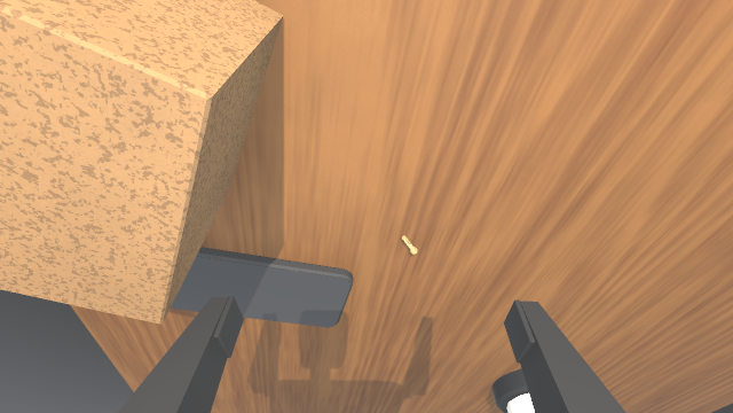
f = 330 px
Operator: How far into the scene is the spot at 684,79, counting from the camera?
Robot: Roughly 6 inches.
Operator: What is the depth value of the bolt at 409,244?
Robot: Roughly 8.6 inches.
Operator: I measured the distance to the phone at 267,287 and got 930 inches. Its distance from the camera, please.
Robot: About 9.4 inches, going by the photo. Is 930 inches a typo?
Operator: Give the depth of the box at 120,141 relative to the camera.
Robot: Roughly 3 inches.
